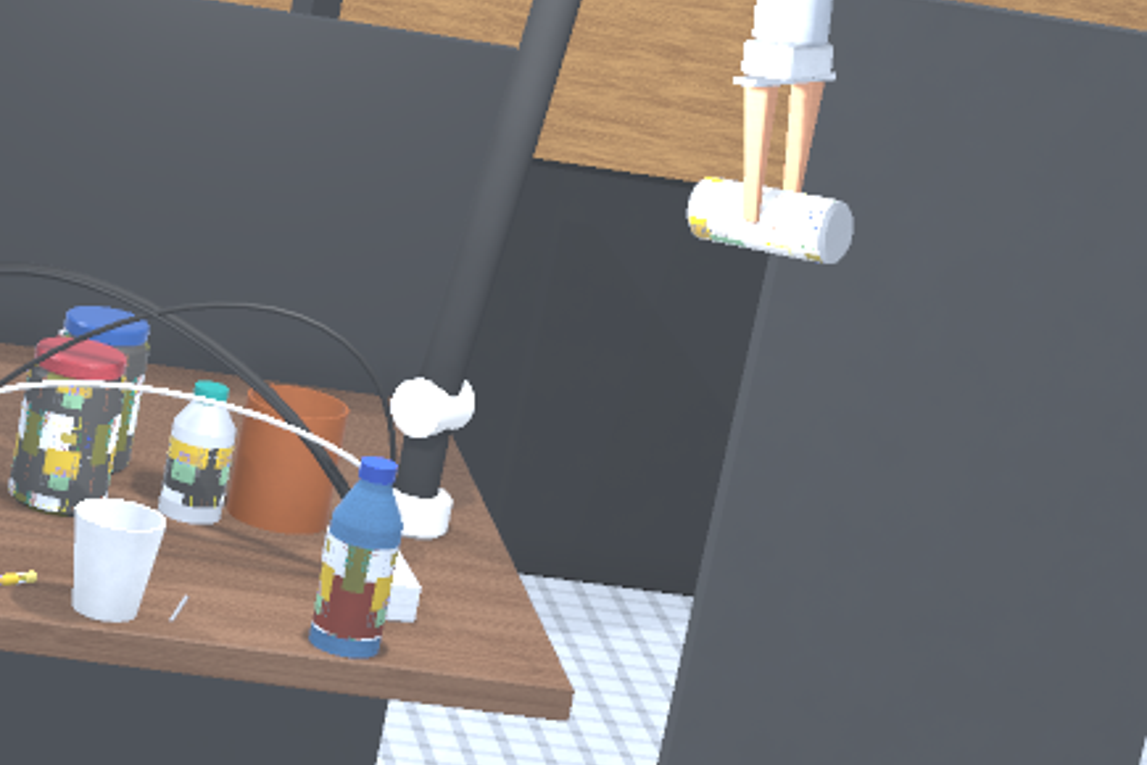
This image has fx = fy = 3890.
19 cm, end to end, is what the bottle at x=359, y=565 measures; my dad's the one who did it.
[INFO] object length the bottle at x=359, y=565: 19 cm
